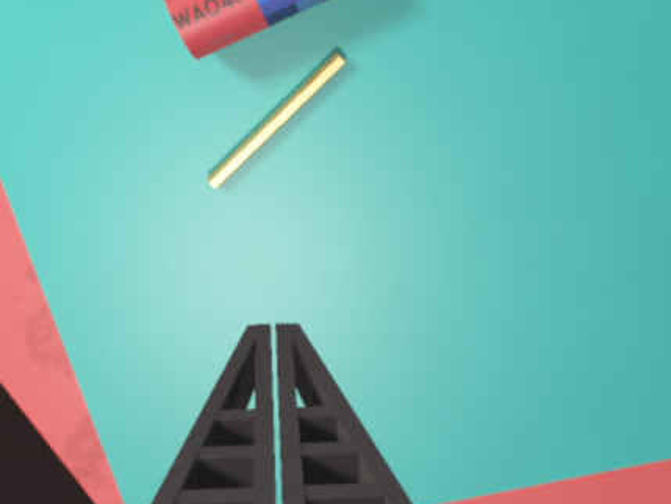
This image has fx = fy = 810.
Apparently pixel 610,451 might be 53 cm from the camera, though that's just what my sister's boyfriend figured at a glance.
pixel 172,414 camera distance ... 39.6 cm
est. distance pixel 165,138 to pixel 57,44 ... 5.6 cm
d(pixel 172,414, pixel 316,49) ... 19.1 cm
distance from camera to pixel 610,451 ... 43.5 cm
